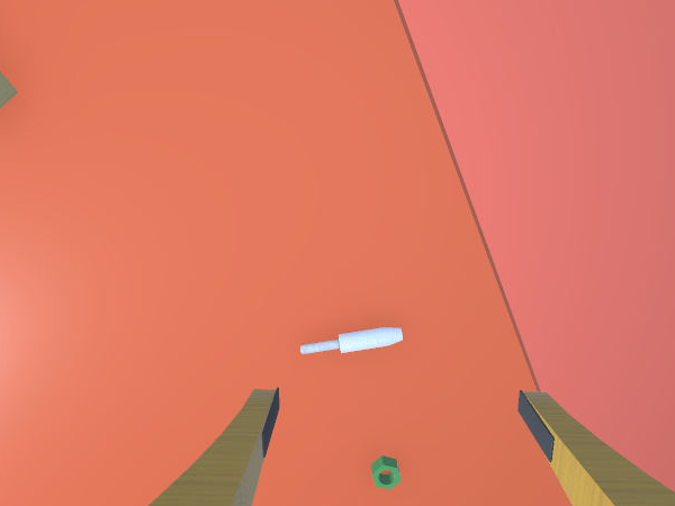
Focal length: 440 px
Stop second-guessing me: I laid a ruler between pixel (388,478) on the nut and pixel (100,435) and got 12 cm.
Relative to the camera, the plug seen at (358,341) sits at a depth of 16.4 cm.
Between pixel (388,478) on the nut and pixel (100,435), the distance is 12 cm.
